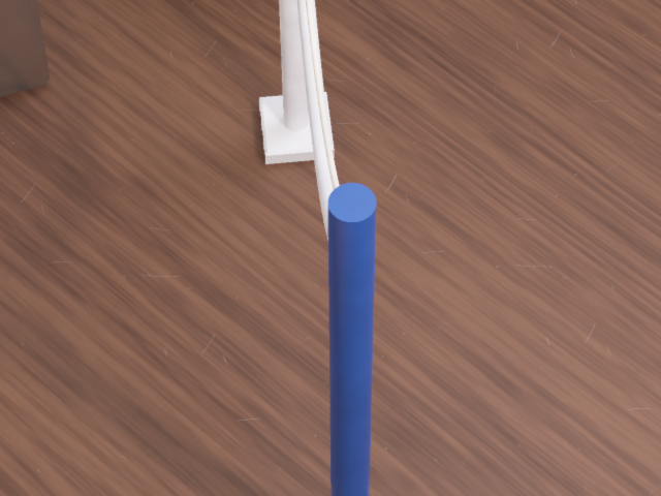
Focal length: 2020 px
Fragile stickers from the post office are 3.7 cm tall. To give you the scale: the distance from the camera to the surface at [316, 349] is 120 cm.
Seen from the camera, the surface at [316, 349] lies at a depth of 120 cm.
